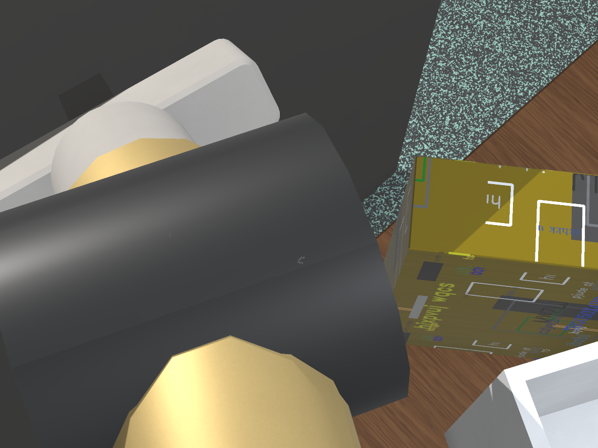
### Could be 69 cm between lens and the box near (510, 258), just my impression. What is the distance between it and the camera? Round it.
Approx. 59 cm

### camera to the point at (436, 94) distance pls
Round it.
Approx. 179 cm

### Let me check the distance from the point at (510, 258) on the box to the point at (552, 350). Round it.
Approx. 20 cm

